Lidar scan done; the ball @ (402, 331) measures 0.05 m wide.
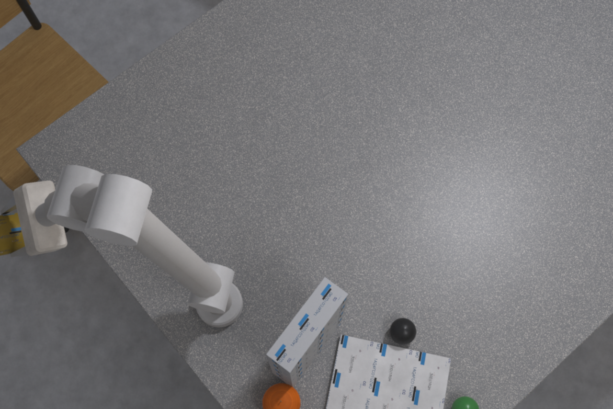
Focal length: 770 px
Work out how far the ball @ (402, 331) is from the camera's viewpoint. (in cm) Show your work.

Physical size = 5.0 cm (as stated)
Edges: (393, 340), (412, 322)
Size in pixels = sqrt((412 - 393)^2 + (340 - 322)^2) = 26 px
Depth = focal length * physical size / size in pixels = 770 * 5.0 / 26 = 148.1 cm
